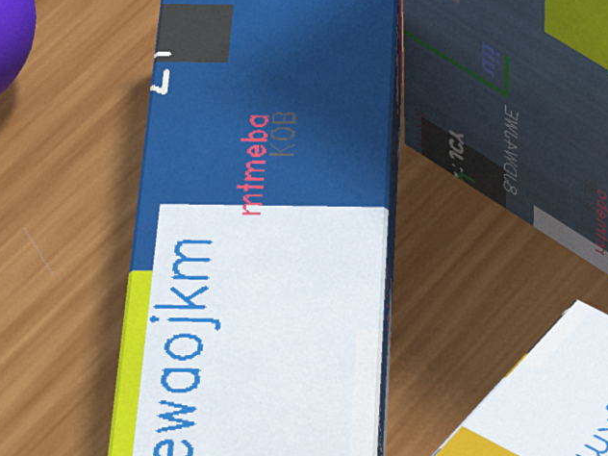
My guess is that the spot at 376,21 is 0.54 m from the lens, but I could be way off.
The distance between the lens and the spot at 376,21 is 0.736 m.
